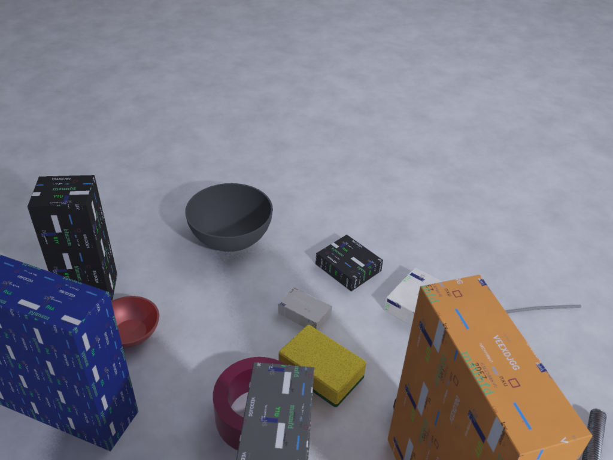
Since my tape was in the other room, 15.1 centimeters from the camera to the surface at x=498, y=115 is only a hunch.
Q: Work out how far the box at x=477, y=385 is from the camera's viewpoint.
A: 53 centimeters
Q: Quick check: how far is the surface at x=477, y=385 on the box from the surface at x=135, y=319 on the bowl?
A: 55.6 centimeters
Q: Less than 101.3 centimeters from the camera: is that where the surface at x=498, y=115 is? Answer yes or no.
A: no
